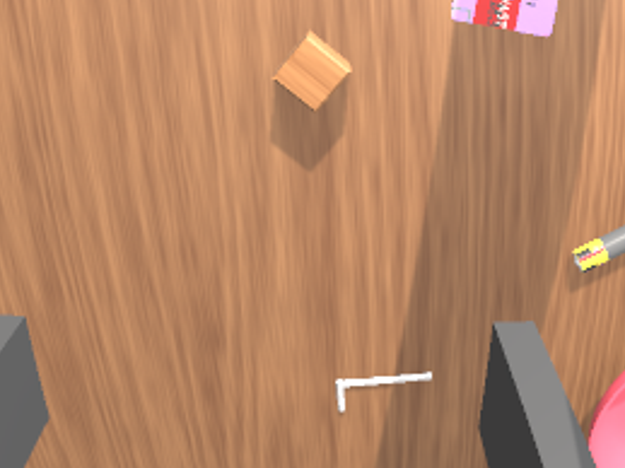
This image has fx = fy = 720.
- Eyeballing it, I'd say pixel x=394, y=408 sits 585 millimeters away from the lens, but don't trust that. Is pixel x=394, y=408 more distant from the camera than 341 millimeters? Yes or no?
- Yes
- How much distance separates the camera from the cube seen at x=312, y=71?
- 333 millimeters
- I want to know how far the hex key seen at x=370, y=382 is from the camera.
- 429 millimeters
